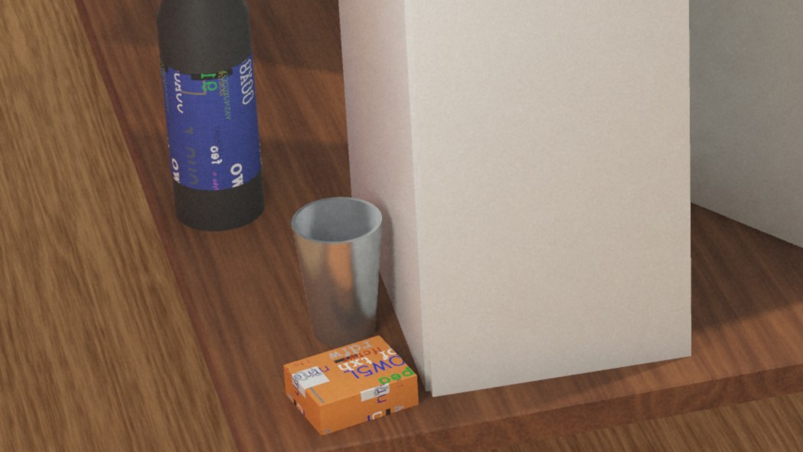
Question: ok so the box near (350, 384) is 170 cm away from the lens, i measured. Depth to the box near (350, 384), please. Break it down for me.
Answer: Depth ≈ 170.0 cm (your figure)
Answer: 170.0 cm
